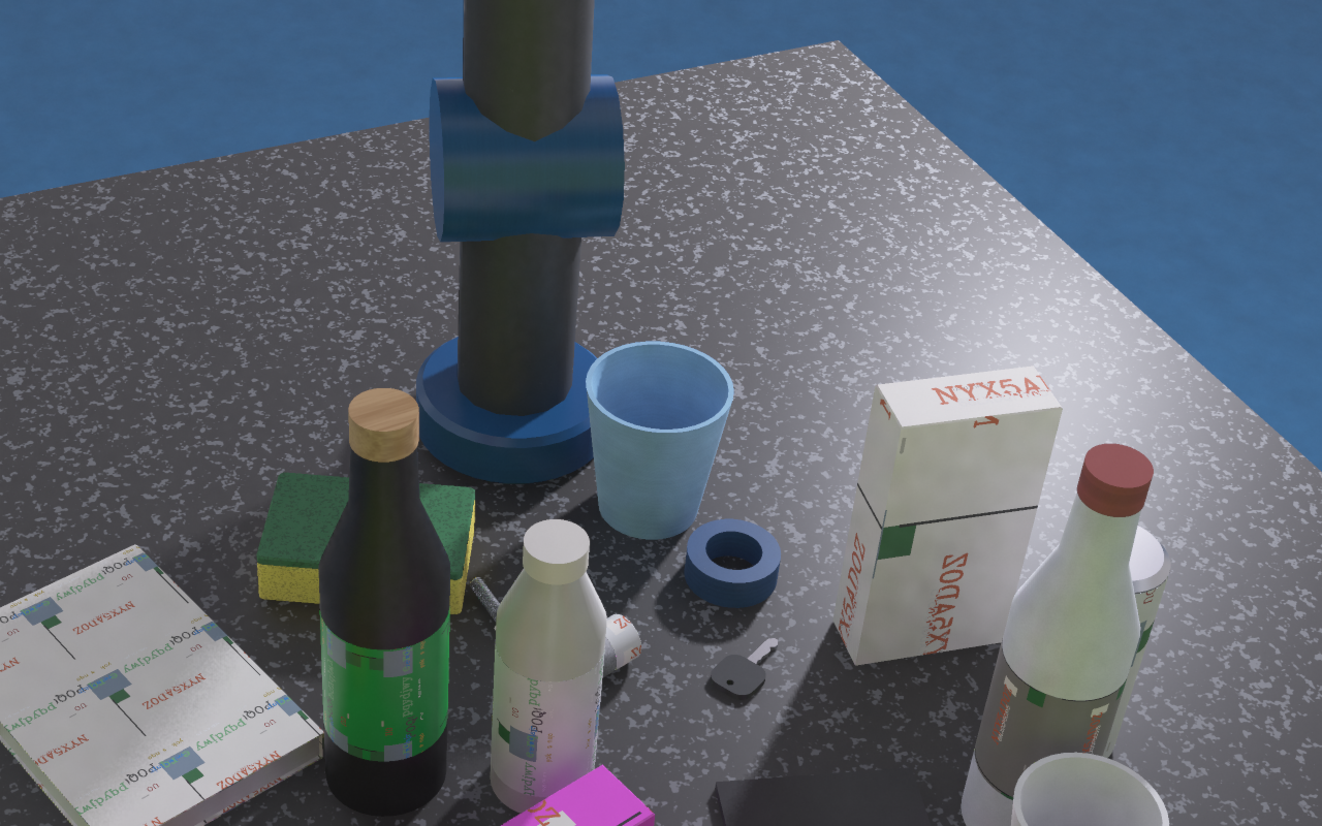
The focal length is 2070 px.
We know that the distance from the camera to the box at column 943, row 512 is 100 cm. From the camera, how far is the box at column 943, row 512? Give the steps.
Distance from the camera = 100.0 cm (given)
There's nothing to calculate: the depth is 100.0 cm.
